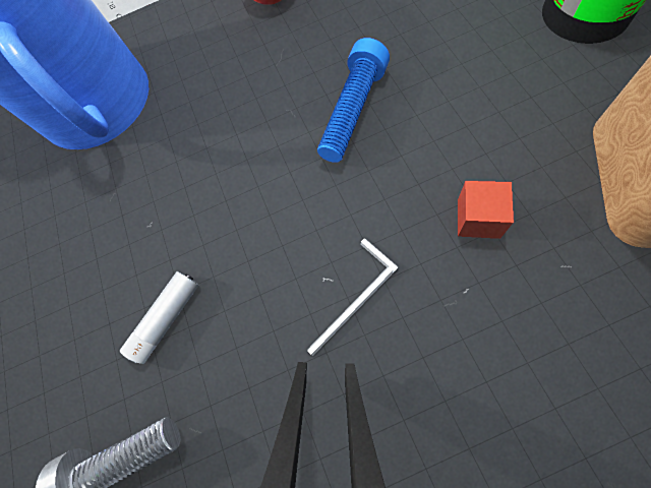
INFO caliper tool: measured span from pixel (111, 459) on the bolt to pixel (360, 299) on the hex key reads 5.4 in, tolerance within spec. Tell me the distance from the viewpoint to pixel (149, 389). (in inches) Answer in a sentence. It's 8 in away.
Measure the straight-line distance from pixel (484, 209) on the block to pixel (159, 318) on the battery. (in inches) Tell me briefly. Straight line: 7 in.
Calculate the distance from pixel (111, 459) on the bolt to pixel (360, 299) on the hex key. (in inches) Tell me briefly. 5.4 in
